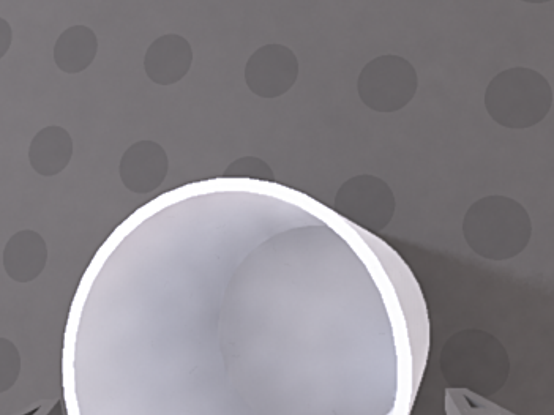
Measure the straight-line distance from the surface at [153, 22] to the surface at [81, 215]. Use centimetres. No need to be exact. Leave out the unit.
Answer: 10
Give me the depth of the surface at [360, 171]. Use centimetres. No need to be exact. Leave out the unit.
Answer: 25
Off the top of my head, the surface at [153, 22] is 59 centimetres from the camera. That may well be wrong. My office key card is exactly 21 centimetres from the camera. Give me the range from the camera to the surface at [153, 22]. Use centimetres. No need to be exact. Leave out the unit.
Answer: 29
